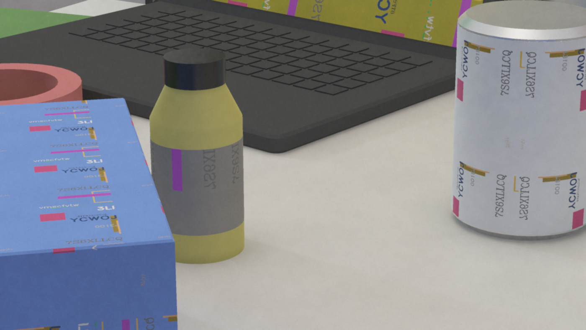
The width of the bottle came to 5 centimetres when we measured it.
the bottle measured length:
12 centimetres
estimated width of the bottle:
5 centimetres
